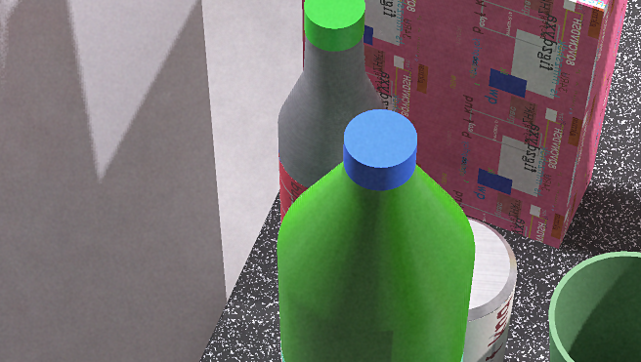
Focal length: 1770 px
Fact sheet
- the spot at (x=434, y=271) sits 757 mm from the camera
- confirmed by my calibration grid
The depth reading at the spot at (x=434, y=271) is 757 mm.
